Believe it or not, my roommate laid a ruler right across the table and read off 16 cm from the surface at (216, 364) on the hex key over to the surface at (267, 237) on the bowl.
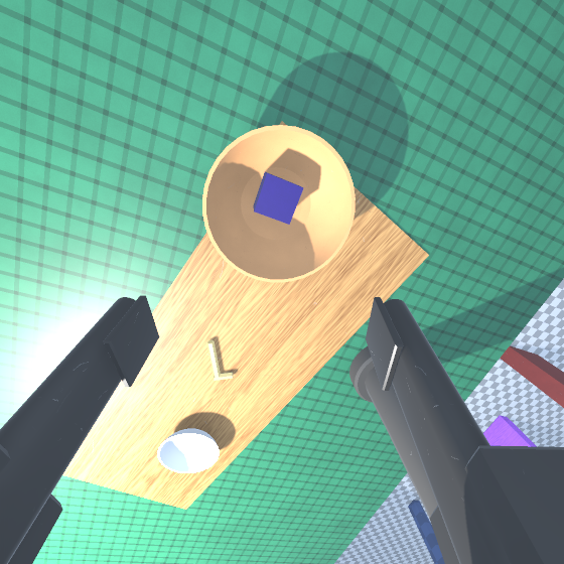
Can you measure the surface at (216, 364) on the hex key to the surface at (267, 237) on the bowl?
16 cm
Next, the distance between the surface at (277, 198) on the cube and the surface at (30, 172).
20.7 cm
